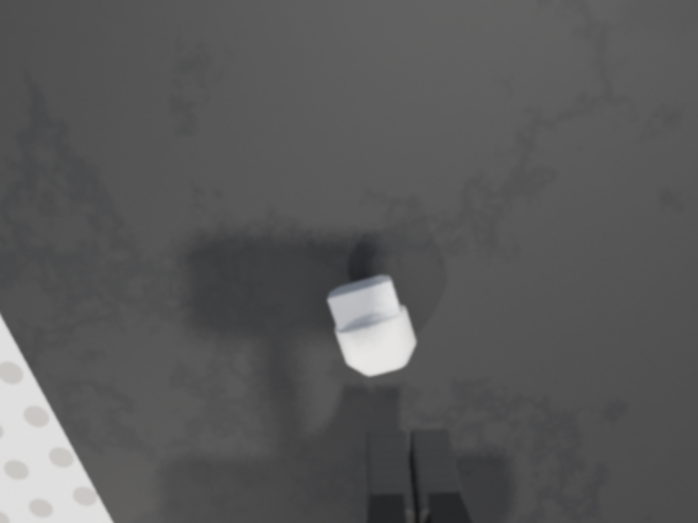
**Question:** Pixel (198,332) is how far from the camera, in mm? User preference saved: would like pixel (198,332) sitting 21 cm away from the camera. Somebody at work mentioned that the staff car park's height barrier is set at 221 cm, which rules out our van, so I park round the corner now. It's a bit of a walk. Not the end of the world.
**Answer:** It's 209 mm away.

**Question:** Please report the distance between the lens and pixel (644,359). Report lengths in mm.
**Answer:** 201 mm.

